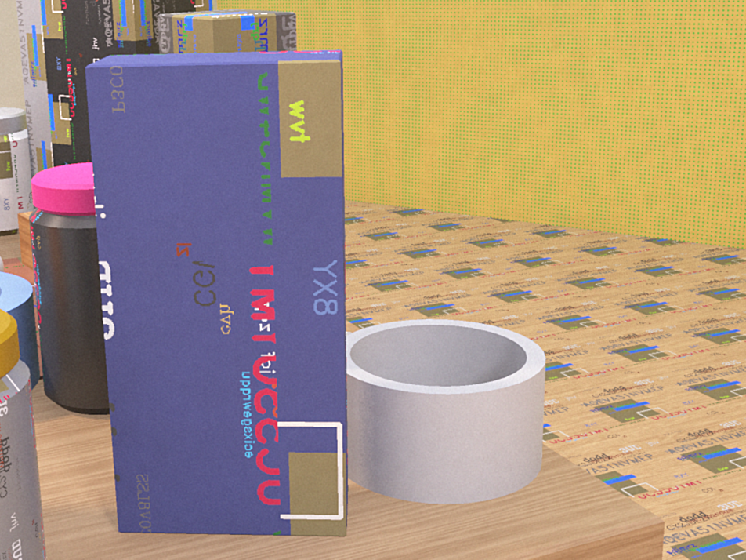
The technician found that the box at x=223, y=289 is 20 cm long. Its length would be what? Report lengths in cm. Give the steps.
Actual size = 20.0 cm (as stated)
No estimate is needed, so the answer is 20.0 cm.
